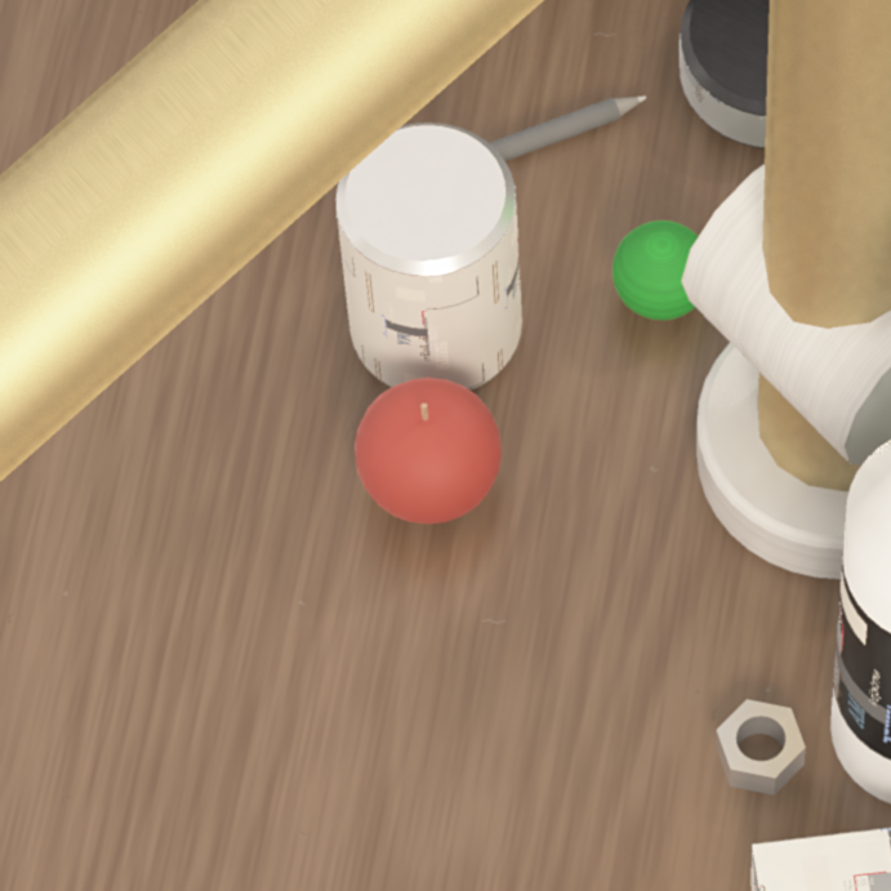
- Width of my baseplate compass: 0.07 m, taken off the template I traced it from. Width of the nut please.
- 0.04 m
